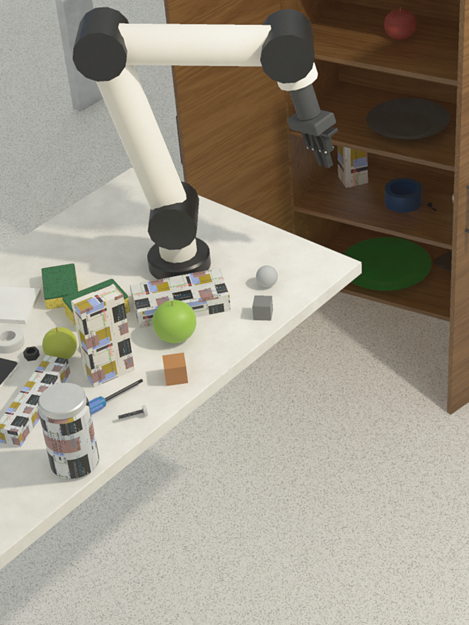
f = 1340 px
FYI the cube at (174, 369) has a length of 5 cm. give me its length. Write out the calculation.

True size: about 5.0 cm (your figure)
There's nothing to calculate: the length is 5.0 cm.
